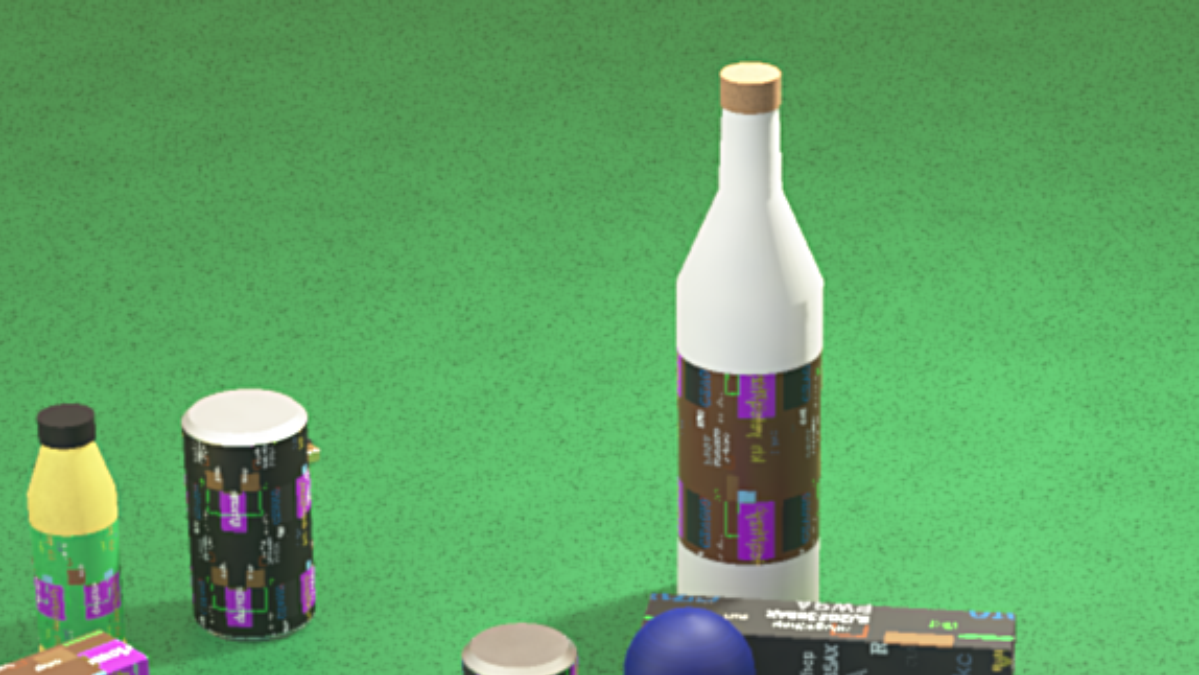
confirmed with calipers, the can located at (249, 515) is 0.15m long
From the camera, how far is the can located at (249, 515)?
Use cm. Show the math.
Actual span: about 15.0 cm (as stated)
Endpoints: (242, 392), (257, 640)
Apparent span = sqrt((257 - 242)^2 + (640 - 392)^2) = 248 px
Focal length: about 4060 px
Distance from the camera = focal length * actual span / apparent span = 4060 * 15.0 / 248 = 245.6 cm
